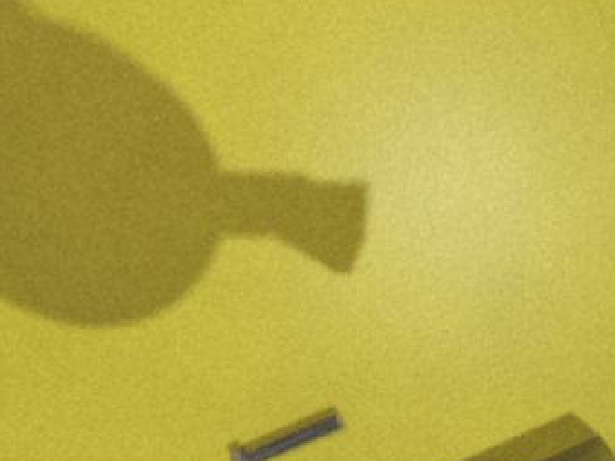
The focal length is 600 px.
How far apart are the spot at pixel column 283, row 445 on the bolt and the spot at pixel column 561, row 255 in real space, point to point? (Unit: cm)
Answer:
11.8 cm.
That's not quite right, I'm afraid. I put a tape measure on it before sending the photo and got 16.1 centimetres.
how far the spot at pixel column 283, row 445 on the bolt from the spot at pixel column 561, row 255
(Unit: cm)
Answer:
16.1 cm.
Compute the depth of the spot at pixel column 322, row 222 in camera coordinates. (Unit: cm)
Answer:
26.7 cm.
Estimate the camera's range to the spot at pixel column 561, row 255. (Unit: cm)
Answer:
27.4 cm.
